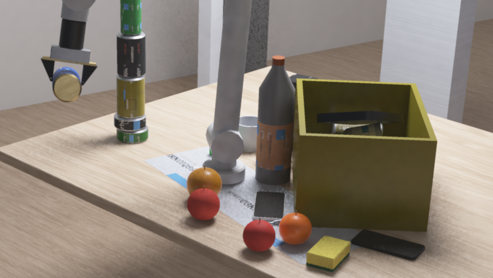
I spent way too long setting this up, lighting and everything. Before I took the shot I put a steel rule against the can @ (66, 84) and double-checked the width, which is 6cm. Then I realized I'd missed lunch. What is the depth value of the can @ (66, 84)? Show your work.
Actual size = 6.0 cm (your figure)
Edge pixels: (52, 84), (81, 84)
Size in pixels = 81 - 52 = 29 px
Focal length ≈ 1070 px
Depth = focal length · actual size / size in pixels = 1070 · 6.0 / 29 = 221.4 cm
